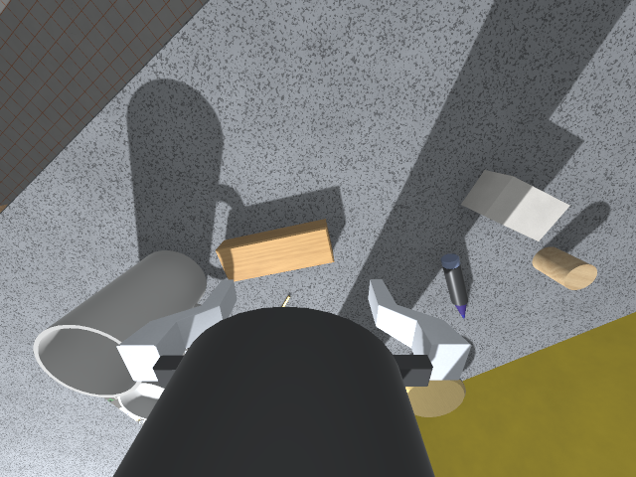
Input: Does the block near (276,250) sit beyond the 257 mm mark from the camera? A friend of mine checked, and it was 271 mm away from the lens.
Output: yes
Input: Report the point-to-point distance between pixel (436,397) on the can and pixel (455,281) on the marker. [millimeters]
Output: roughly 192 mm
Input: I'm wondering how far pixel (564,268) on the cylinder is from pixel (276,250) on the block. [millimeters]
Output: roughly 325 mm
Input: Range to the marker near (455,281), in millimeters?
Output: roughly 300 mm
